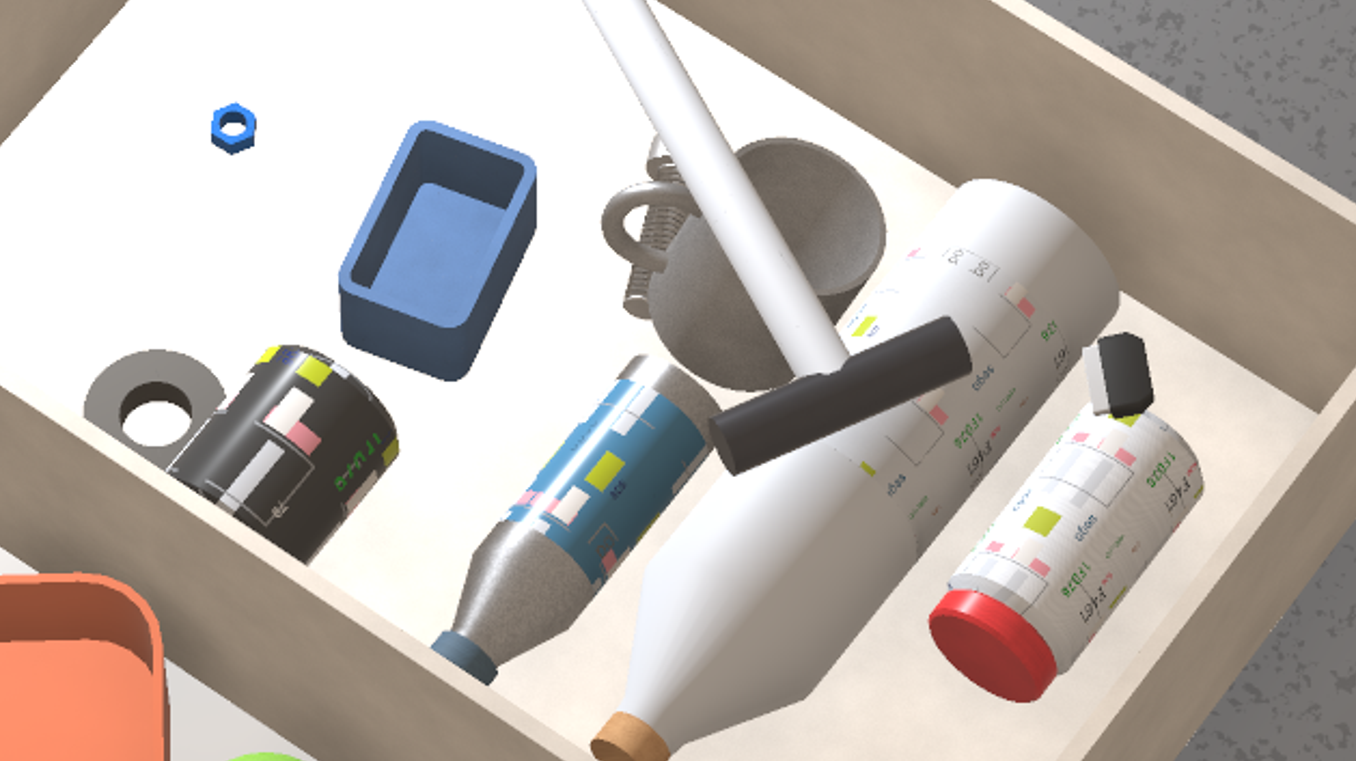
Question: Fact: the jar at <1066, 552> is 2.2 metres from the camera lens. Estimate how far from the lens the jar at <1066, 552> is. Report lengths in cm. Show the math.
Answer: Depth = 220.0 cm, as given
So the depth is 220.0 cm.
